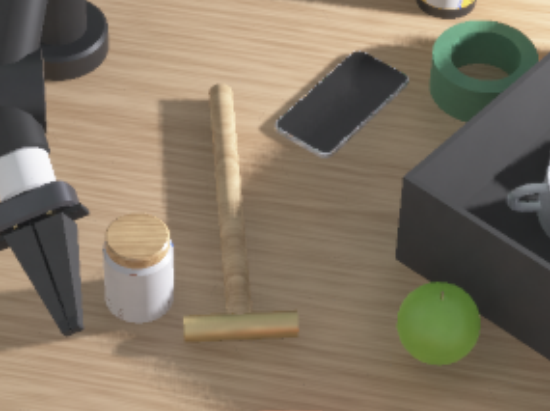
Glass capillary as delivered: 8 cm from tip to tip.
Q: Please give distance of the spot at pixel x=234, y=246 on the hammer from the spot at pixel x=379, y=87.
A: 29 cm
